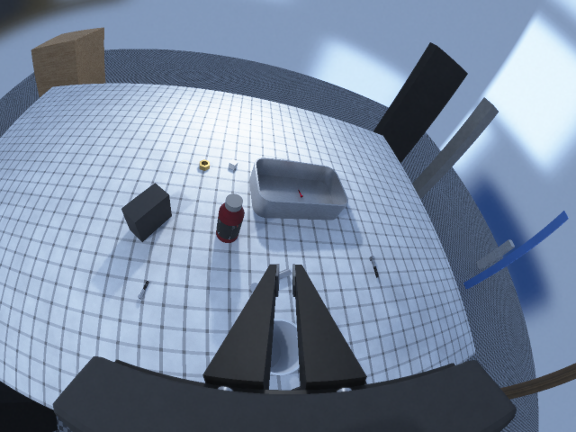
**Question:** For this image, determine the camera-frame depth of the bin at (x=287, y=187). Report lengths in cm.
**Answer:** 59.3cm, roughly.

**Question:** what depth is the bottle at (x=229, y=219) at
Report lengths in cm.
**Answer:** That's 38.7cm.

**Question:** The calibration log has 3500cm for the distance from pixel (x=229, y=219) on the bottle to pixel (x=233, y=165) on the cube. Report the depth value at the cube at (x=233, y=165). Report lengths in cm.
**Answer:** Somewhere near 55.9cm.

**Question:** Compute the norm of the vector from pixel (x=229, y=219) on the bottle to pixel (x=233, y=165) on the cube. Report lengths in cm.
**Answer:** About 22.1cm, going by the photo. Is 3500cm a typo?

